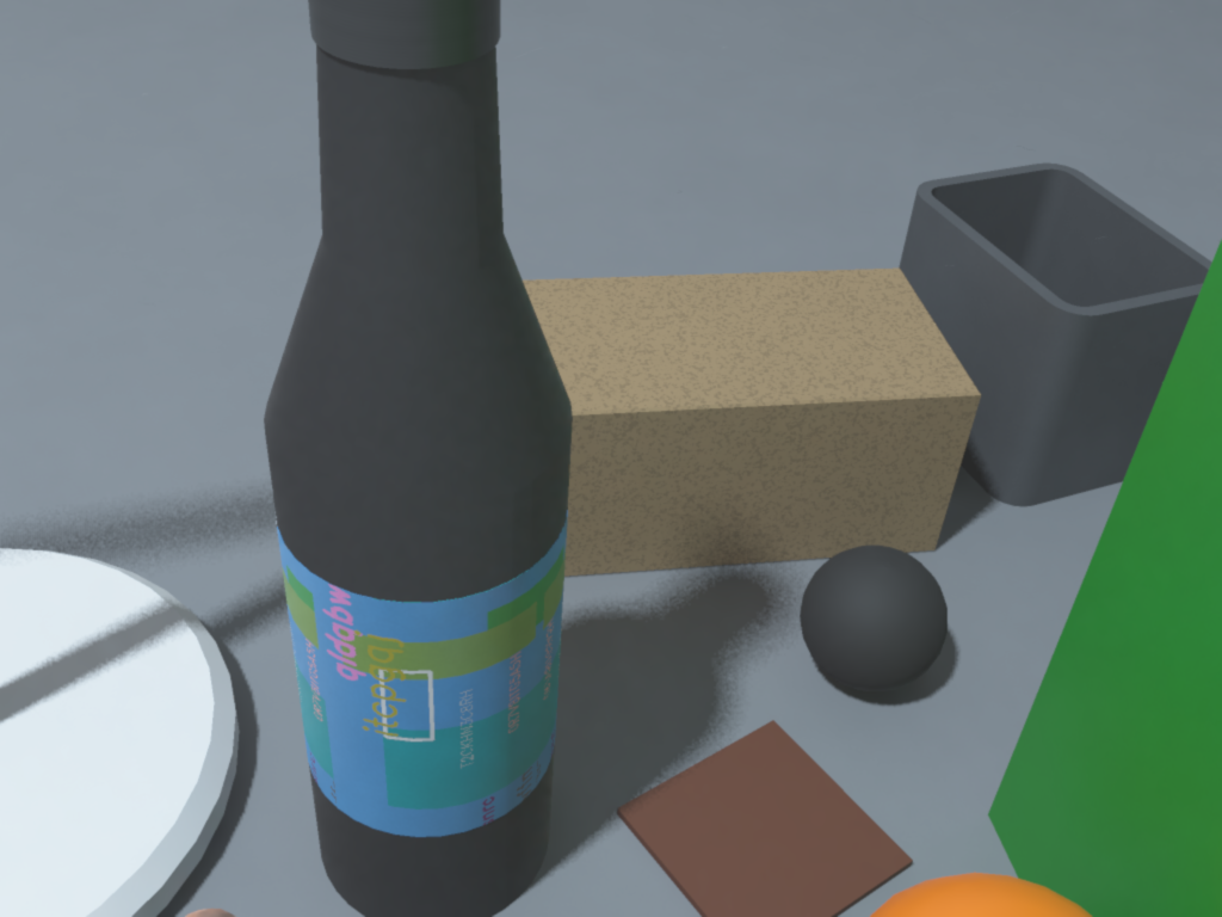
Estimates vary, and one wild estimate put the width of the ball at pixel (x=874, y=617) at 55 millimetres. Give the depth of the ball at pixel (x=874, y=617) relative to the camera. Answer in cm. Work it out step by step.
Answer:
Real size ≈ 4.1 cm
Opposite edges: (800, 617), (946, 617)
Apparent size = 946 - 800 = 146 px
Focal length ≈ 1300 px
Depth = focal length · real size / apparent size = 1300 · 4.1 / 146 = 36.5 cm
